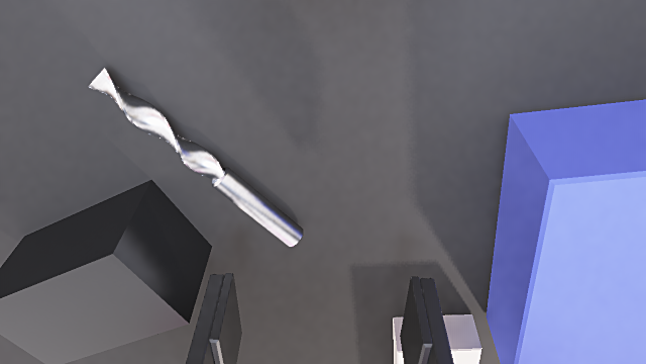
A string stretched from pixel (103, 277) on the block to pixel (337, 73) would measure 0.073 metres.
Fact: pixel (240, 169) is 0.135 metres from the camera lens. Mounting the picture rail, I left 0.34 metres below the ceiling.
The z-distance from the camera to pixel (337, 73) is 0.116 metres.
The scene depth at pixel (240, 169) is 0.135 metres.
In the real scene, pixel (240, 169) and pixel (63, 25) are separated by 0.056 metres, point to point.
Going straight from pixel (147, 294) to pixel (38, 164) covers 0.052 metres.
